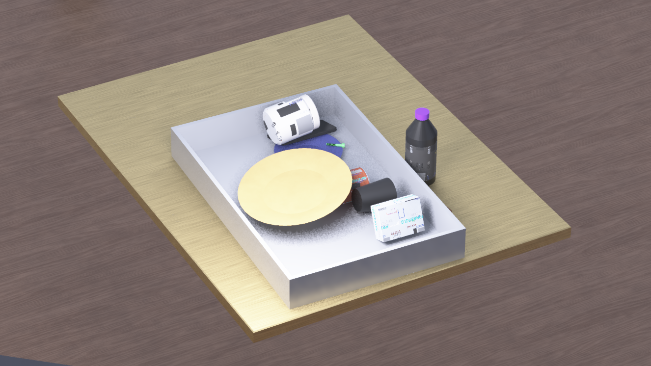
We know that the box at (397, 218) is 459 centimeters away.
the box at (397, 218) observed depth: 459 centimeters
